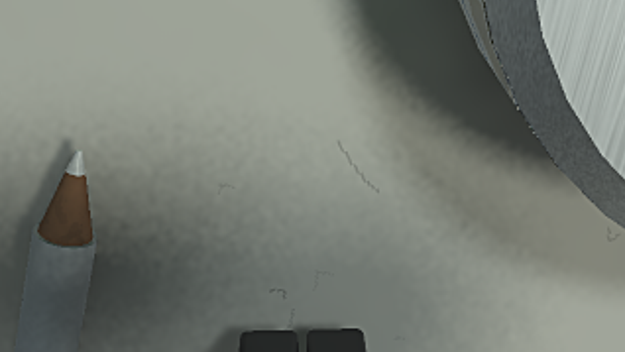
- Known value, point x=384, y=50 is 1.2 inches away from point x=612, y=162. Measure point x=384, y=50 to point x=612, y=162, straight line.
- 1.2 inches
